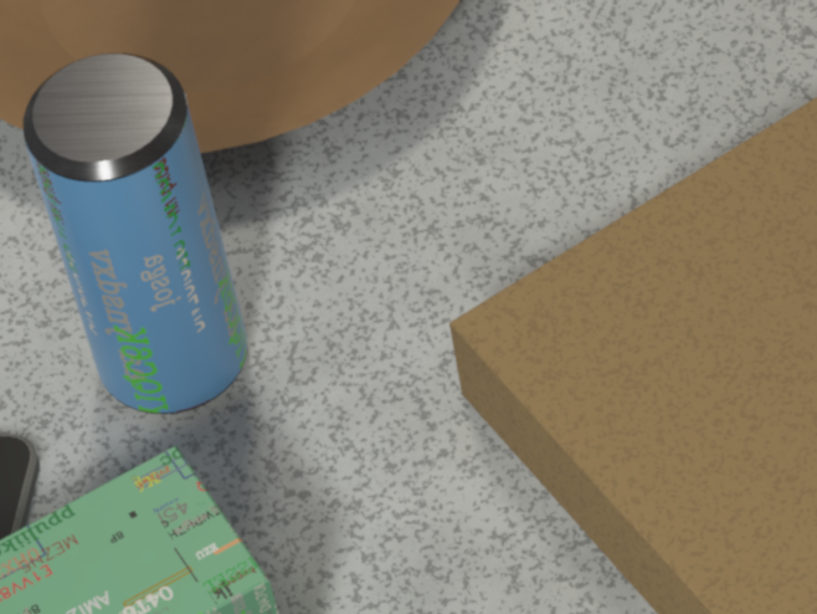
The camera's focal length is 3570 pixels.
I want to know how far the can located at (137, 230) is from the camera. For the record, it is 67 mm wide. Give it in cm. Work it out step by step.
Actual size = 6.7 cm (as stated)
Edges: (60, 253), (215, 213)
Apparent size = sqrt((215 - 60)**2 + (253 - 213)**2) = 160 px
Distance = focal length * actual size / apparent size = 3570 * 6.7 / 160 = 149.5 cm
